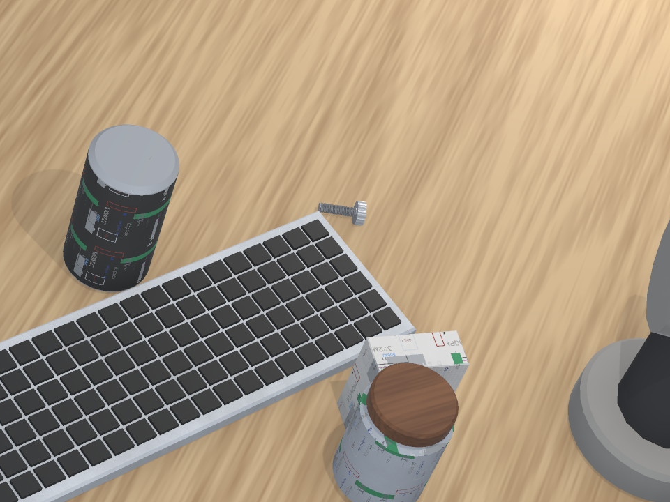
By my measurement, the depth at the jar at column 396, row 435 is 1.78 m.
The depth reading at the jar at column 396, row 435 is 1.78 m.
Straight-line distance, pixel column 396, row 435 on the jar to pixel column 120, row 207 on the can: 0.32 m.
